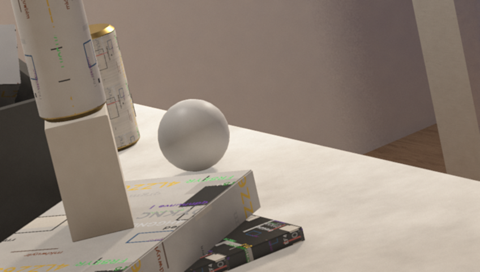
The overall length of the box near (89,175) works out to 0.09 meters.
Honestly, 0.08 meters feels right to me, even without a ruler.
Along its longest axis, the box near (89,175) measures 0.09 meters.
